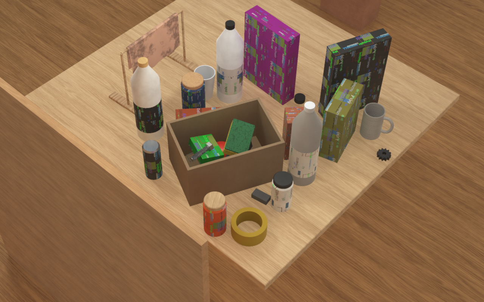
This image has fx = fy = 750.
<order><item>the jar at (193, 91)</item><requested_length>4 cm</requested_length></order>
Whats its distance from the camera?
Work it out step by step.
Physical span ≈ 11.6 cm
Opposite edges: (192, 72), (194, 108)
Span in the image = √((194 - 192)² + (108 - 72)²) = 36 px
Depth = focal length × physical span / span in the image = 750 × 11.6 / 36 = 241.7 cm
